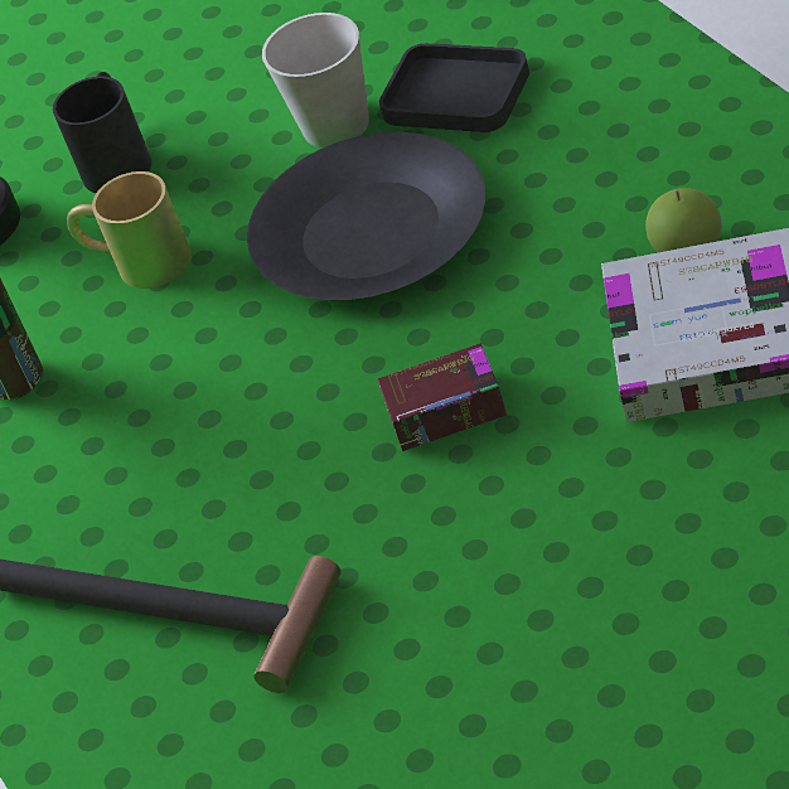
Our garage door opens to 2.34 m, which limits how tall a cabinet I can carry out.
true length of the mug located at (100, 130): 0.1 m
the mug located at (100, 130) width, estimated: 0.07 m
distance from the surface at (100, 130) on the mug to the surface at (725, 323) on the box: 0.63 m
